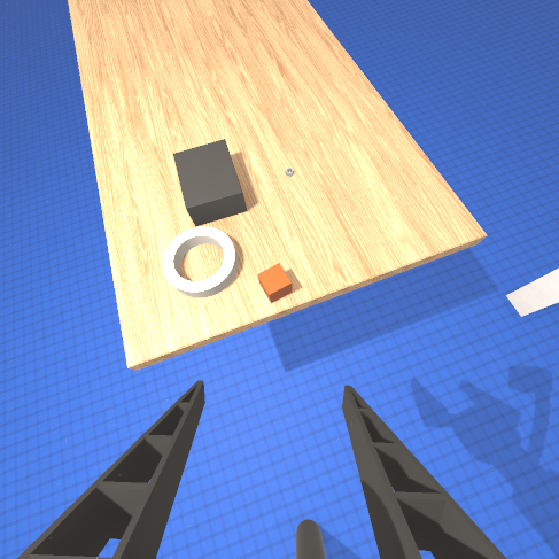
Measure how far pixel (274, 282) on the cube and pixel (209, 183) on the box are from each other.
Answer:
0.194 meters.
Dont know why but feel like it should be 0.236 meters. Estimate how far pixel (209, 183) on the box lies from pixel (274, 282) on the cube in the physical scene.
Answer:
0.194 meters.
